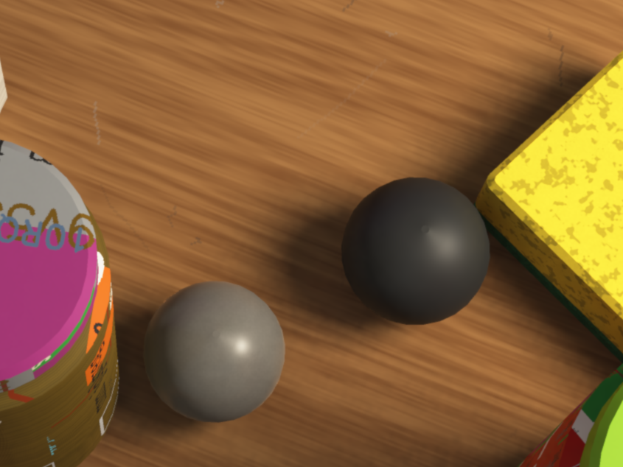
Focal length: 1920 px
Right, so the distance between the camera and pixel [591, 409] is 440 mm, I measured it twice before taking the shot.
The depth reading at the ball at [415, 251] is 530 mm.
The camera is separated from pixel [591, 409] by 440 mm.
